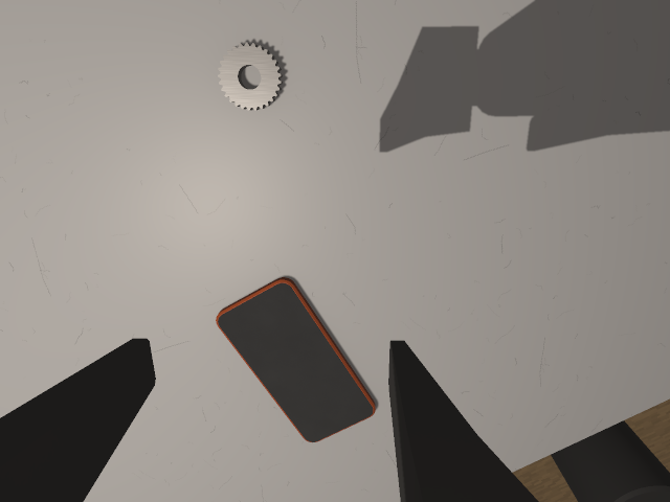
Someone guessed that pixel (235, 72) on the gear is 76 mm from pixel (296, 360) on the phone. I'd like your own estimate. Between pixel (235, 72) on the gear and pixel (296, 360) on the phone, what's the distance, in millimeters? 219
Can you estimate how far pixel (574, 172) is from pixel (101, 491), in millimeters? 495
